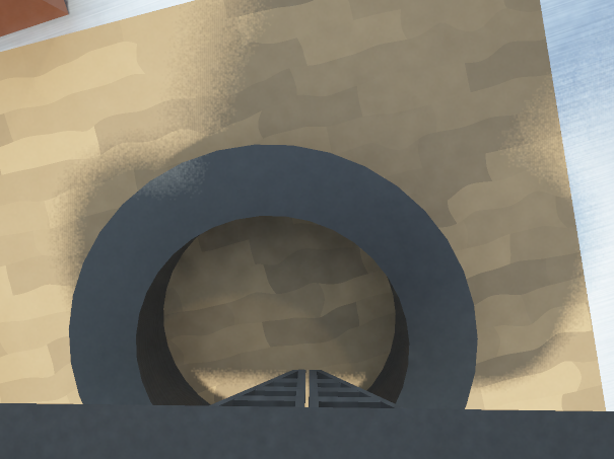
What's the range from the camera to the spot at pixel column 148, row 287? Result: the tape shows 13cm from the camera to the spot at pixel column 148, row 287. 13cm
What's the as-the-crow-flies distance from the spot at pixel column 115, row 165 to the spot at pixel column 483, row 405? around 14.2cm
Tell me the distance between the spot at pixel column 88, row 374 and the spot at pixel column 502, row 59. around 15cm
